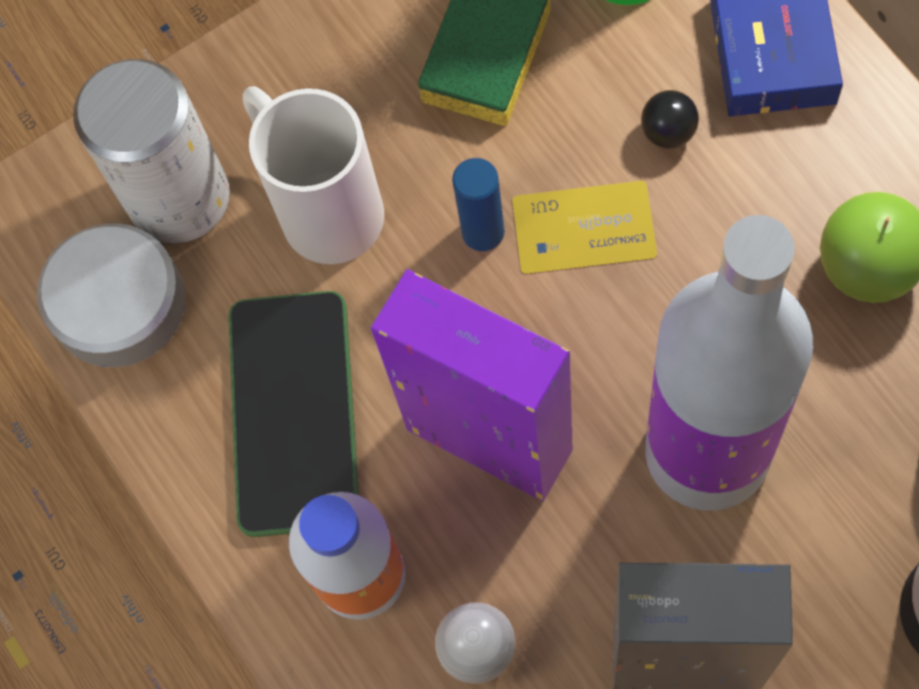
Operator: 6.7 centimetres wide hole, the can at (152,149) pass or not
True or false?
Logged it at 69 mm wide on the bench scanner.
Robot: false
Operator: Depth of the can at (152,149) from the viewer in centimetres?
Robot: 99.8 centimetres
